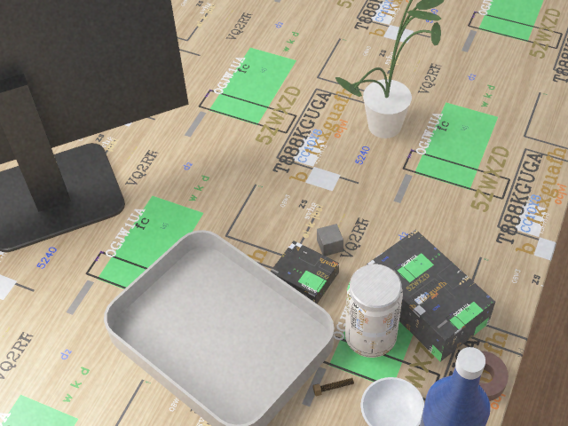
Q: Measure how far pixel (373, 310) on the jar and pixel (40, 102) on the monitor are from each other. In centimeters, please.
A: Roughly 58.4 centimetres.
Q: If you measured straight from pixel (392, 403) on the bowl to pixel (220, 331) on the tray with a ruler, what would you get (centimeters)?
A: About 27.6 centimetres, straight-line.
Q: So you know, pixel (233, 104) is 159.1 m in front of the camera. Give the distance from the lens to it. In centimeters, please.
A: I think there's been a mix-up: it looks like 159.1 centimetres, not 159.1 m.
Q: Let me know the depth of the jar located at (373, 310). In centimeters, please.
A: About 116.6 centimetres.
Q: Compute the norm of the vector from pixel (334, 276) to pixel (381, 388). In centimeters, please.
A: approx 19.9 centimetres
